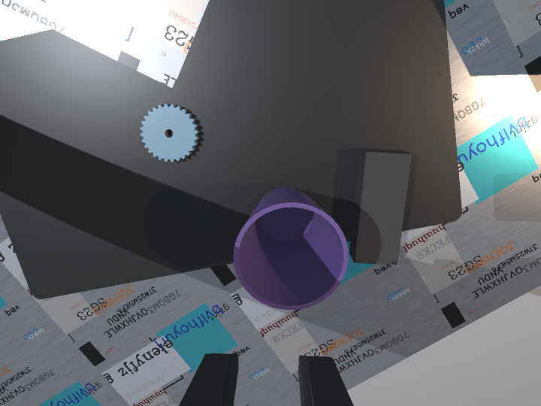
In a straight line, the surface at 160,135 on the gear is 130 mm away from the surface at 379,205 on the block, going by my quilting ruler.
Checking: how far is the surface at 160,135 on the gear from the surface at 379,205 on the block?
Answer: 130 mm
